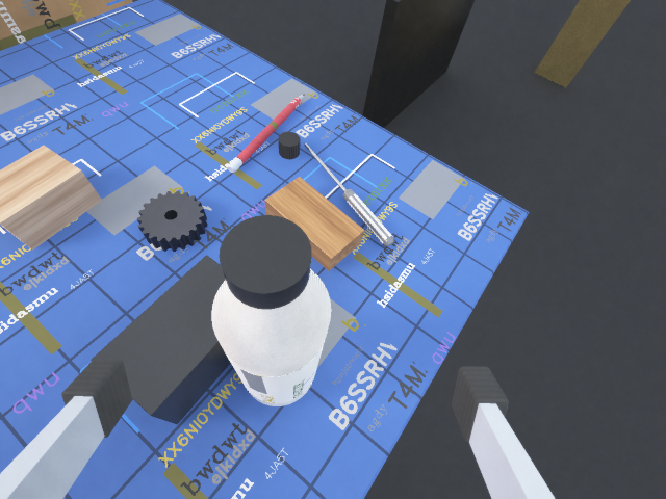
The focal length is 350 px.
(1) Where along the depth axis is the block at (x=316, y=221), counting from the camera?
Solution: 0.297 metres.
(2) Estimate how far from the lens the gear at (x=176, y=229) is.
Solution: 0.287 metres.
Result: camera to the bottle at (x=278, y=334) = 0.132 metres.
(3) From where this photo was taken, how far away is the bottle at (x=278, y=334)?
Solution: 0.132 metres.
